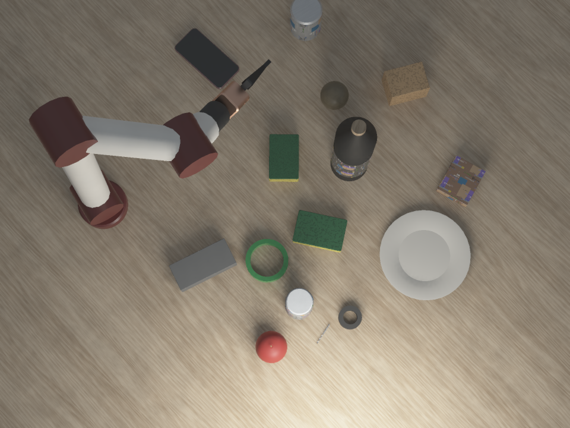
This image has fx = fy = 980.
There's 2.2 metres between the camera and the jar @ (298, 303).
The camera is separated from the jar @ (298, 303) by 2.2 metres.
